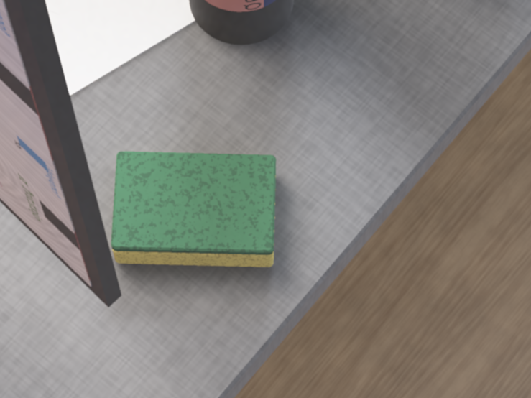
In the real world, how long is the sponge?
8.5 centimeters

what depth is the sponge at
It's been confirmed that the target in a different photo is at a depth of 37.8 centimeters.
86.8 centimeters

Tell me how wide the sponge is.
5.9 centimeters

